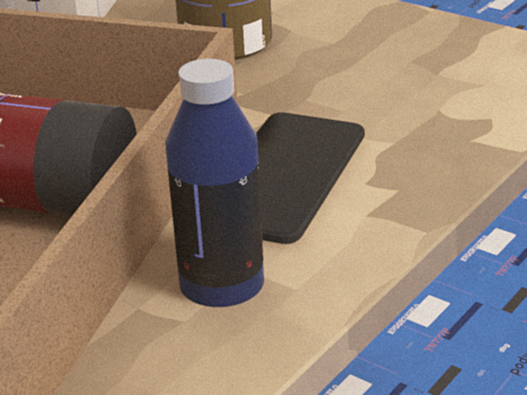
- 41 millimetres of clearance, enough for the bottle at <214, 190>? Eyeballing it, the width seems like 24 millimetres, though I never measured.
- No
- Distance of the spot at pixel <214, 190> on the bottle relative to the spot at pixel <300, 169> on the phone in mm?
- ~169 millimetres
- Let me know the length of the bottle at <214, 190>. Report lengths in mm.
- ~151 millimetres
